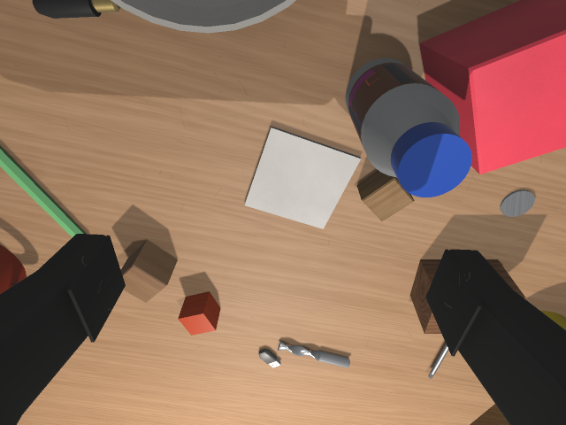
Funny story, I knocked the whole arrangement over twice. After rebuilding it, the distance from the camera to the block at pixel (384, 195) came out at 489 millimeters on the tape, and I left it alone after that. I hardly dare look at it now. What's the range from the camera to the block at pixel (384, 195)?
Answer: 489 millimeters
